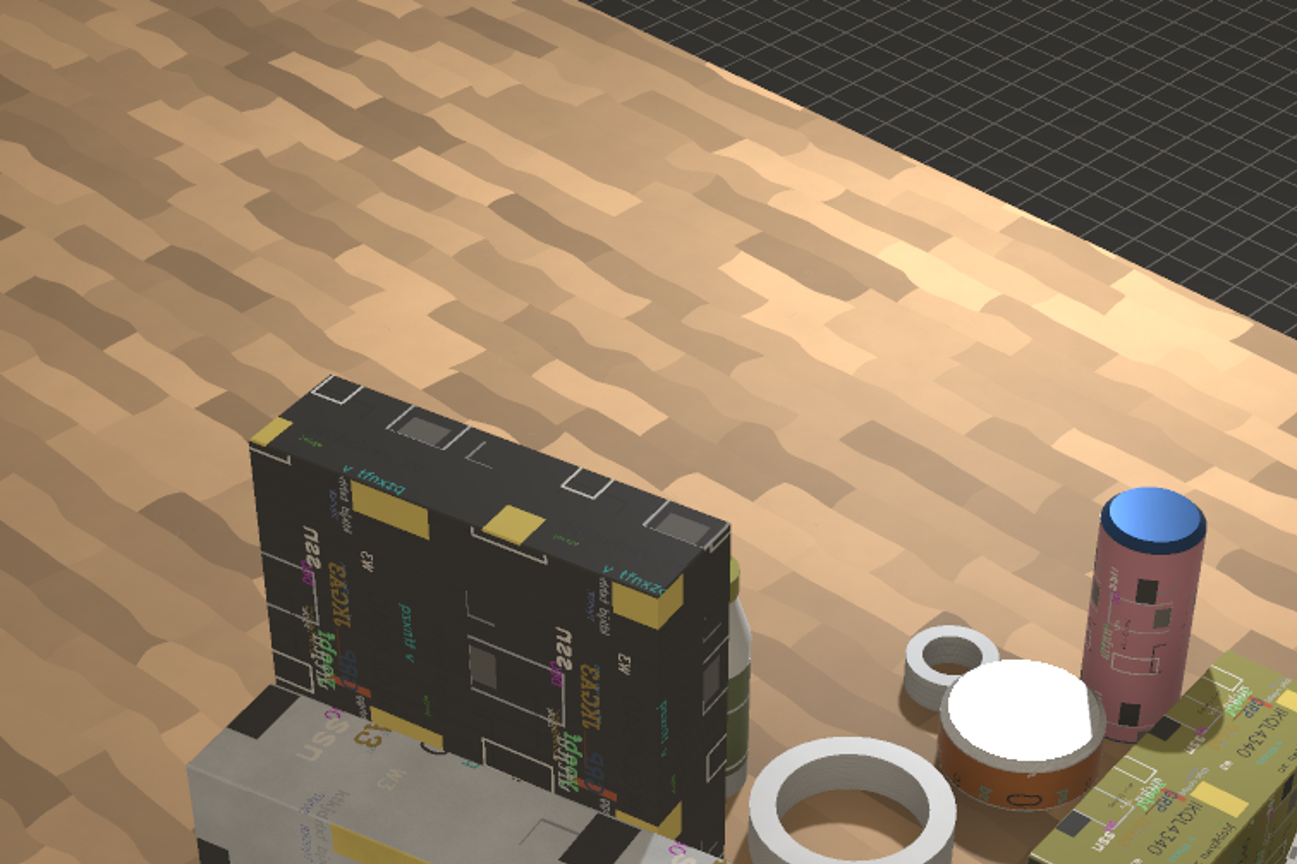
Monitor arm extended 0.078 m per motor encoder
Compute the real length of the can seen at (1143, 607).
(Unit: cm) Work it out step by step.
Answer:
Depth ≈ 140.3 cm
Endpoints: (1120, 740), (1159, 487)
Size in the image = √((1159 − 1120)² + (740 − 487)²) = 256 px
Focal length ≈ 2750 px
Actual size = depth × size in the image / focal length = 140.3 × 256 / 2750 = 13.1 cm
